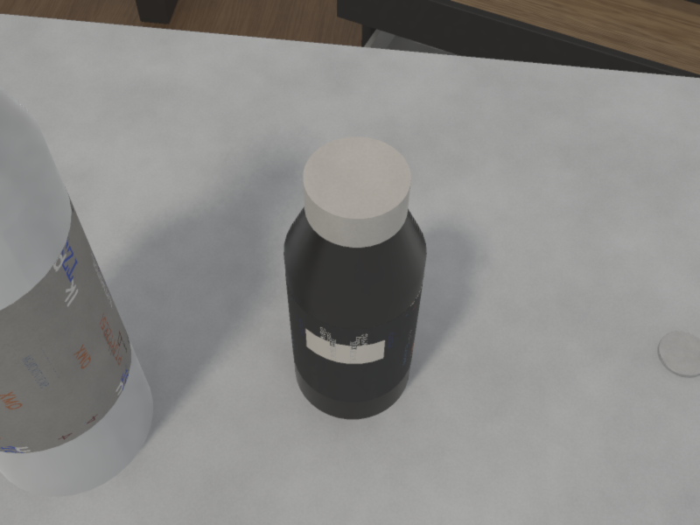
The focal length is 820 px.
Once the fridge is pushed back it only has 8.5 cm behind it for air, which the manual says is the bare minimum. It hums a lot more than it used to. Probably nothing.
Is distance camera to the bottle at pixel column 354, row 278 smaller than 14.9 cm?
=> no
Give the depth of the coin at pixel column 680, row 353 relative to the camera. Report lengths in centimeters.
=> 32.3 cm
